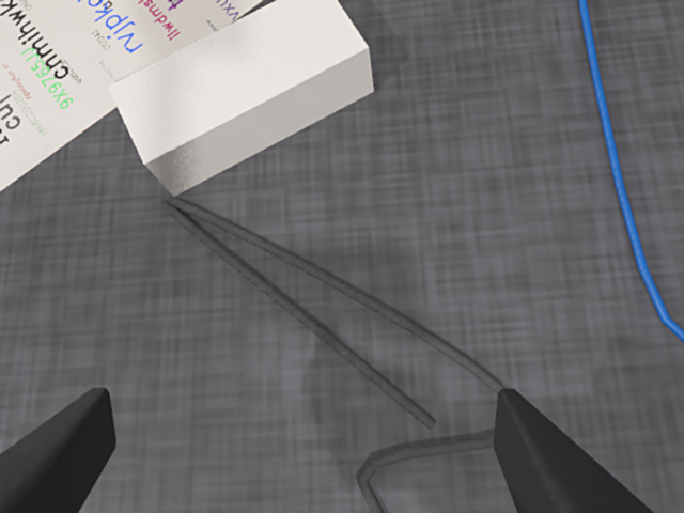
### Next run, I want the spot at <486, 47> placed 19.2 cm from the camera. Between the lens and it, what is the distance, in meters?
0.264 m

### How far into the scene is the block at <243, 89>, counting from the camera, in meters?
0.235 m

